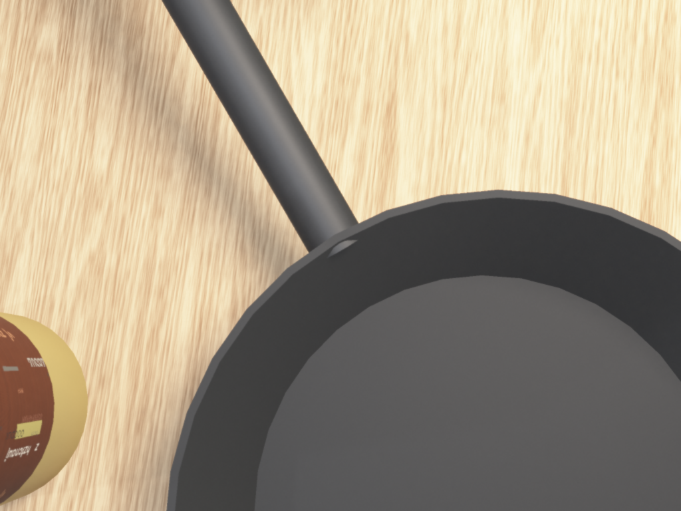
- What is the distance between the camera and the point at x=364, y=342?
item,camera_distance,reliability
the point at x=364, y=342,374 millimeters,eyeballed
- 336 millimeters
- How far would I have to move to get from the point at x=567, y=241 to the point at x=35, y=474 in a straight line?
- 215 millimeters
